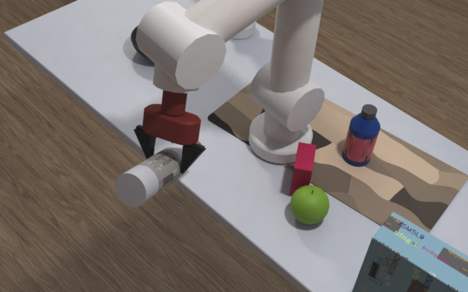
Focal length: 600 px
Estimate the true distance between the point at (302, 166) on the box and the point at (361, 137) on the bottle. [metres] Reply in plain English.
The distance is about 0.148 m.

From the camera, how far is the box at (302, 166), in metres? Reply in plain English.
About 1.145 m from the camera.

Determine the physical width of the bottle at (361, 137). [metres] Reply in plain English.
0.06 m

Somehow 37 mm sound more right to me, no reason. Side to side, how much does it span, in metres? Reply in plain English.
It measures about 0.06 m.

